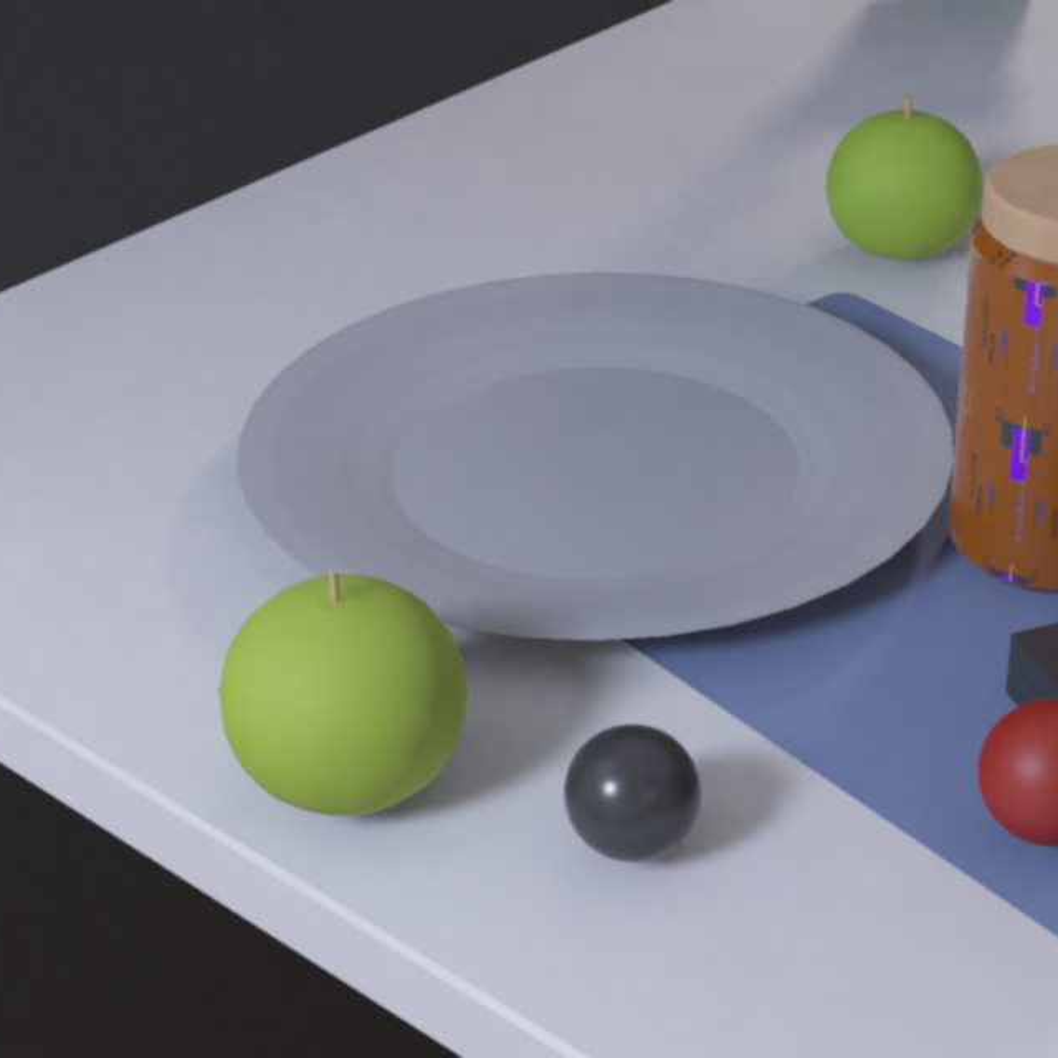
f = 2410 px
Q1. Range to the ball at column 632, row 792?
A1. 677mm.

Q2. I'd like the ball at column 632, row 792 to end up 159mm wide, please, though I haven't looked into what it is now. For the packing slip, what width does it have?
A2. 38mm.

